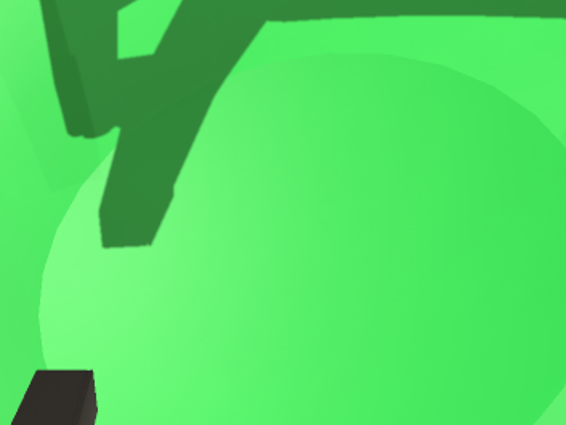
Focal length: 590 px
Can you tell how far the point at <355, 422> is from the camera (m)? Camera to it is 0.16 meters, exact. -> 0.16 meters
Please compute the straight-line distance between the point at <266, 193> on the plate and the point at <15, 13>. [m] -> 0.061 meters
